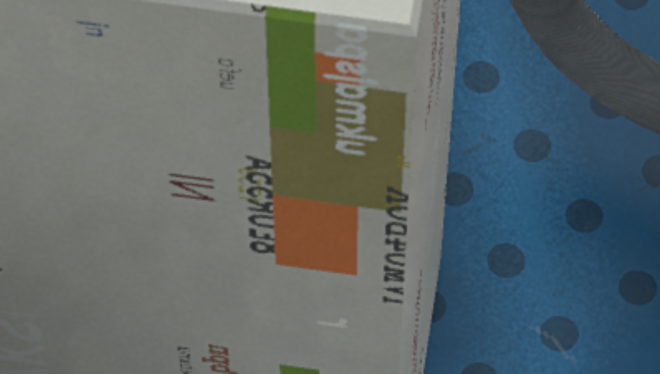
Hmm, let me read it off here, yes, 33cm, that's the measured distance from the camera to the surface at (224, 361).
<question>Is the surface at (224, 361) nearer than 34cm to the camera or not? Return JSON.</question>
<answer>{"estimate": true}</answer>
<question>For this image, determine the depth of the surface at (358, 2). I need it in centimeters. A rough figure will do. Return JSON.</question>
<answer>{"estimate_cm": 26}</answer>
